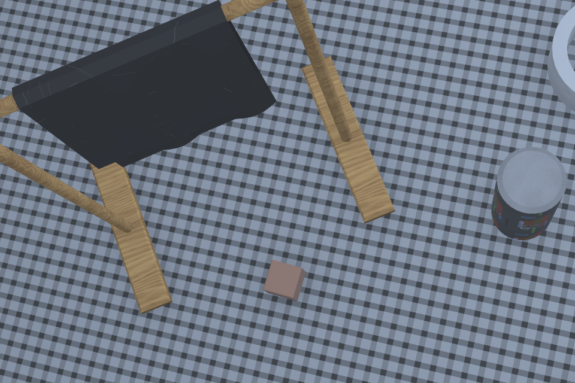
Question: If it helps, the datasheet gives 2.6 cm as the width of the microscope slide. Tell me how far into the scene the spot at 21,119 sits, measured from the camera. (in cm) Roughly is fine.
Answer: 103

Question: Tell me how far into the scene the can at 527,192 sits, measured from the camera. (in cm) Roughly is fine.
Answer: 81

